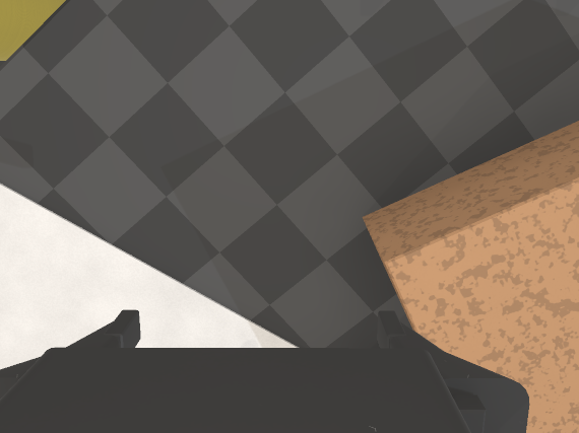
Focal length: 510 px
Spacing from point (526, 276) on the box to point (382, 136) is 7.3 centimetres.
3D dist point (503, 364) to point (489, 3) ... 12.7 centimetres.
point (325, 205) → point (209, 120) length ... 5.6 centimetres.
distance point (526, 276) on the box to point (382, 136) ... 7.3 centimetres.
